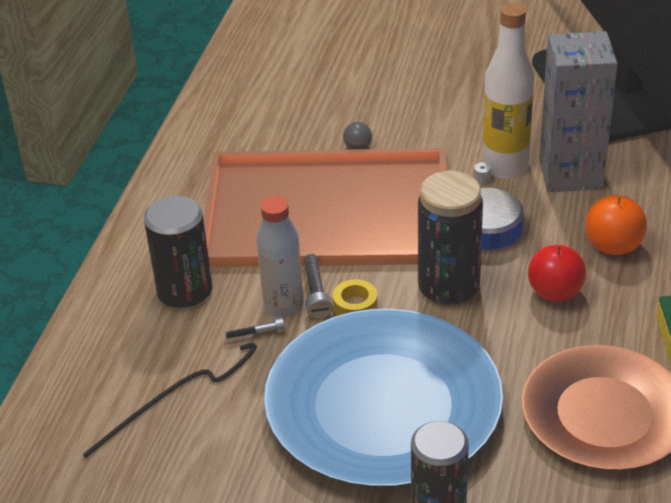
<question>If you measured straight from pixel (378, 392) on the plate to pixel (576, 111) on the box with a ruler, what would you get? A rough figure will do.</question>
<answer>0.4 meters.</answer>
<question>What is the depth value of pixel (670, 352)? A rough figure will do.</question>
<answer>1.5 meters.</answer>
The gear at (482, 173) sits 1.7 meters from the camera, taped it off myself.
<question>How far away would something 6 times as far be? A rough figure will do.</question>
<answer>10.2 meters.</answer>
